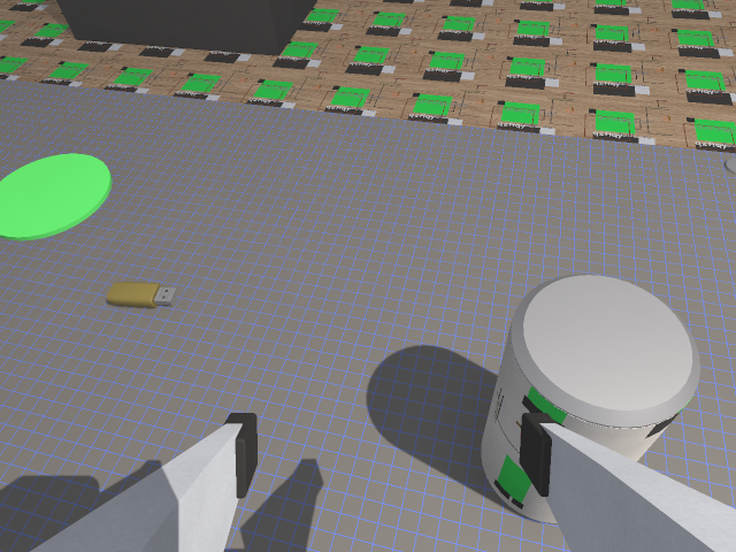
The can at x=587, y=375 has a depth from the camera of 18.6 cm.
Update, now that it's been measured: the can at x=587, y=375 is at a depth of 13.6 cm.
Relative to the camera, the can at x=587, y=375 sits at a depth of 13.6 cm.
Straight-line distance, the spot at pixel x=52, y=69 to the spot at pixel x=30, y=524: 159.7 cm.
